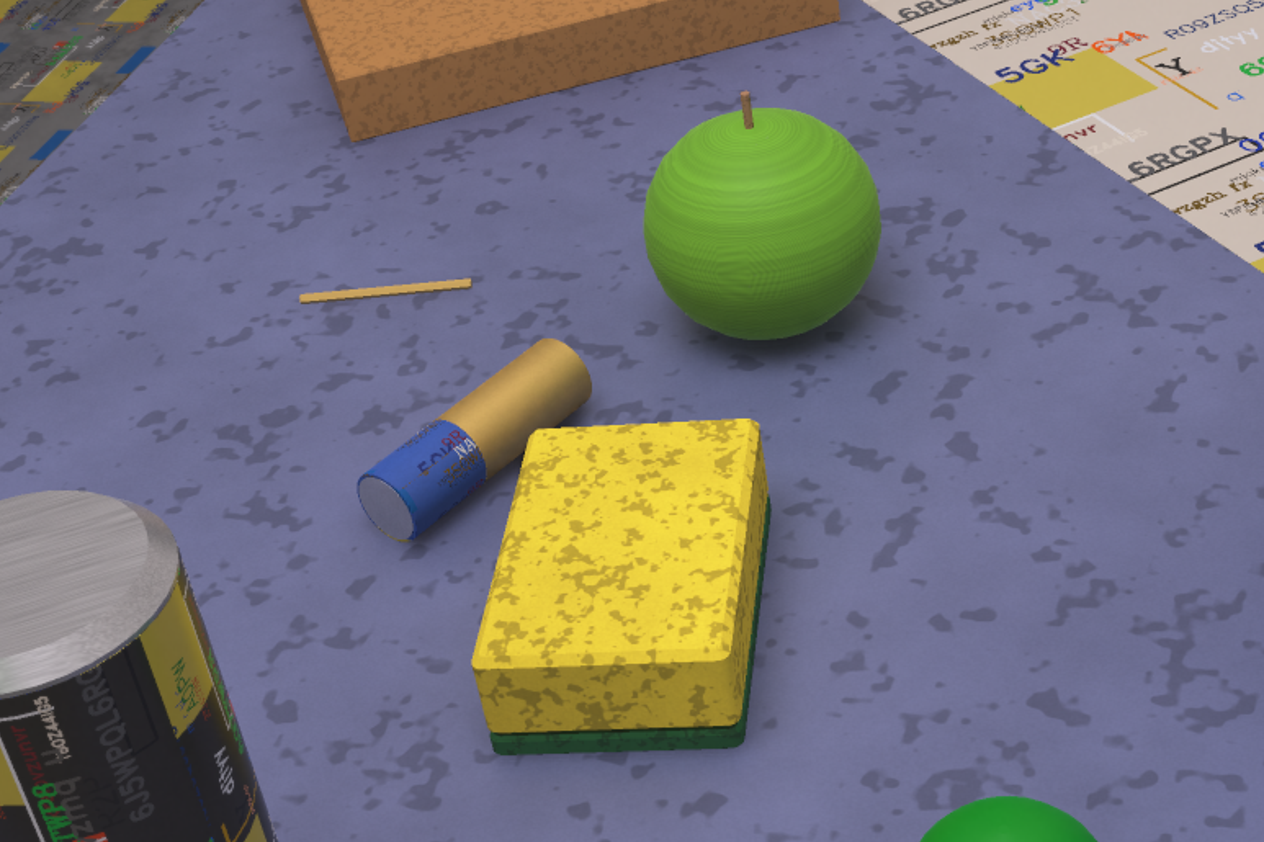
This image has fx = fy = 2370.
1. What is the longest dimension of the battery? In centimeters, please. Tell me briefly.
The overall length of the battery works out to 7 cm.
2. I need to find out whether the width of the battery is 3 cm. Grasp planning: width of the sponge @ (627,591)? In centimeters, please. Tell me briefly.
The sponge @ (627,591) measures 7 cm across.
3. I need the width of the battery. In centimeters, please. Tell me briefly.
Measured across, the battery comes to 2 cm.
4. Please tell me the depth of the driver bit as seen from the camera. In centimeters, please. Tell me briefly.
Measured from the camera, the driver bit is 71 cm away.
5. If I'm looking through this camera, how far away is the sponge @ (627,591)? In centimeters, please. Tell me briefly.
The camera is separated from the sponge @ (627,591) by 54 cm.
